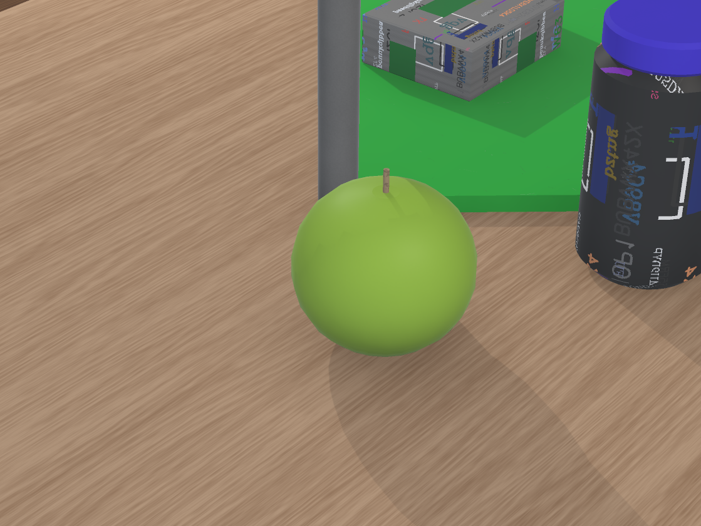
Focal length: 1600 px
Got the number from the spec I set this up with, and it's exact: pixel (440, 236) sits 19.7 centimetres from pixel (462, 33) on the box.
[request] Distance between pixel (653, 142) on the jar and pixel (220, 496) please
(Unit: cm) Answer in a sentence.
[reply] A string stretched from pixel (653, 142) on the jar to pixel (220, 496) would measure 19.2 centimetres.
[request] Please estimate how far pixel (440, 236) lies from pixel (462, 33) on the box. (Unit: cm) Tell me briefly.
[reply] Straight-line distance, pixel (462, 33) on the box to pixel (440, 236): 19.7 centimetres.
